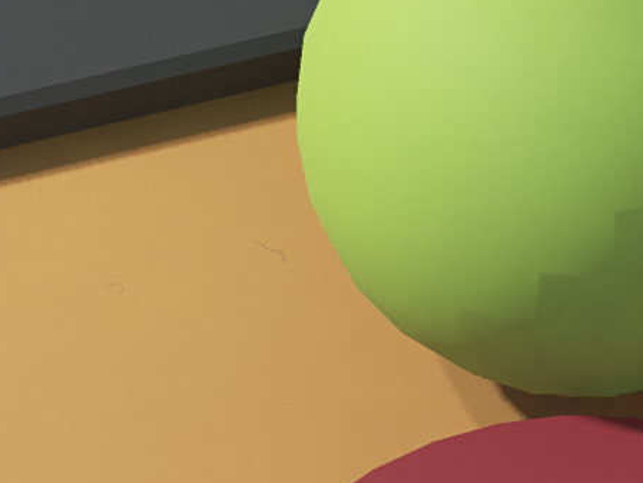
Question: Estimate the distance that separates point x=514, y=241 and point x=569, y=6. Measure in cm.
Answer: The vector from point x=514, y=241 to point x=569, y=6 has a length of 3.2 centimetres.

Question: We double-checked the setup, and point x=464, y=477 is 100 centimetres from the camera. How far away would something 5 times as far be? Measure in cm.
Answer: That comes to 500 centimetres.

